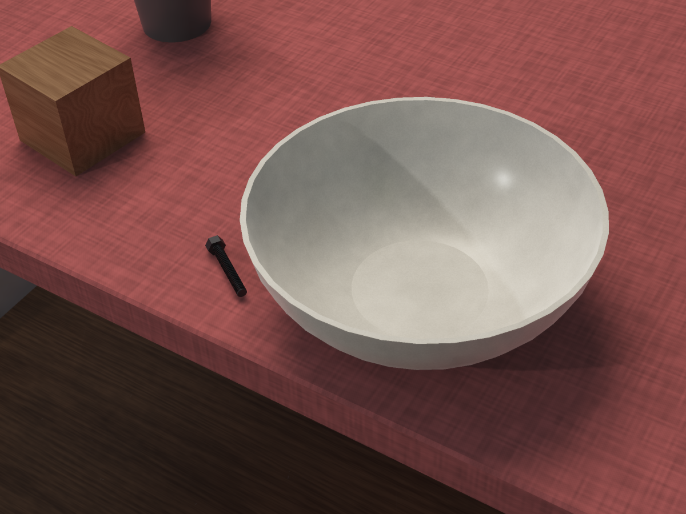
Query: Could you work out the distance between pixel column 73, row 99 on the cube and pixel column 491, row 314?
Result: Around 278 millimeters, point to point.
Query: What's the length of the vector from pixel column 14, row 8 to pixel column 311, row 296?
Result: The distance is about 397 millimeters.
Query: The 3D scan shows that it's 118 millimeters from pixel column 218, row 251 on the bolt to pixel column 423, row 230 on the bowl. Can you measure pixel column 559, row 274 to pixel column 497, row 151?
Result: It comes to 88 millimeters.
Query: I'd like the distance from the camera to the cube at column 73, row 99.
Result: 622 millimeters from the camera.
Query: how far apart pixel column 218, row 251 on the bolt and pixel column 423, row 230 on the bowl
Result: The stated value is 118 millimeters.
